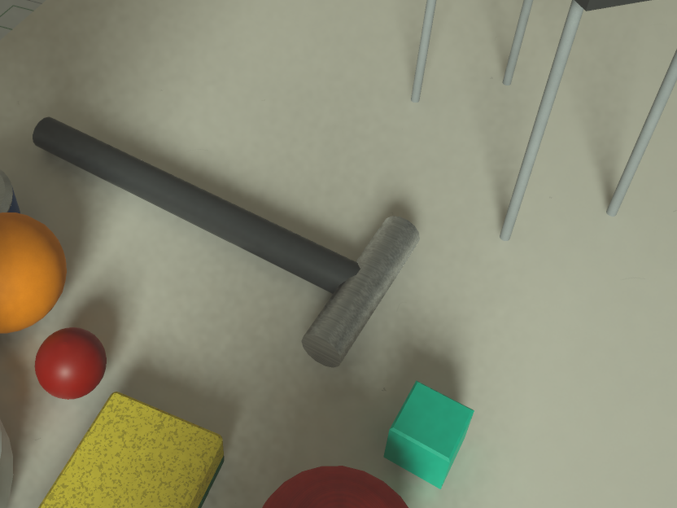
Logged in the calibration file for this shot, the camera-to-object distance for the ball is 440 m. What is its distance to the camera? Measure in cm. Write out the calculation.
440 m can't be right, so I'll go by the picture.
True size ≈ 3.8 cm
Edge pixels: (35, 363), (106, 363)
Size in pixels = 106 − 35 = 71 px
Focal length ≈ 790 px
Distance from the camera = focal length × true size ÷ size in pixels = 790 × 3.8 ÷ 71 = 42.3 cm
